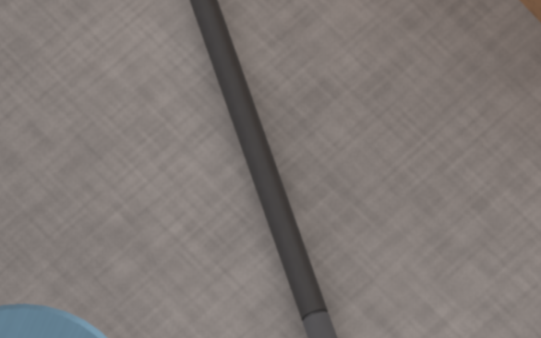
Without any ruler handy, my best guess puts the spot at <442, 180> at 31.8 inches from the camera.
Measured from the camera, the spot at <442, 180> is 35.7 inches away.
